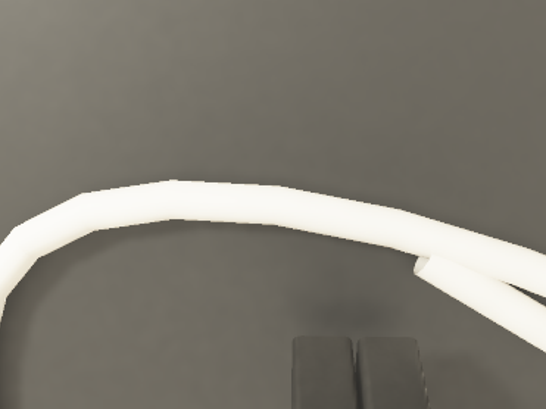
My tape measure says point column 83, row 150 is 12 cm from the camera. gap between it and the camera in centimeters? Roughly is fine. 12 cm.
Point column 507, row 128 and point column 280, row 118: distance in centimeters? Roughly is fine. 3 cm.
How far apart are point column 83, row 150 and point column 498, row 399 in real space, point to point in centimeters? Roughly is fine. 8 cm.
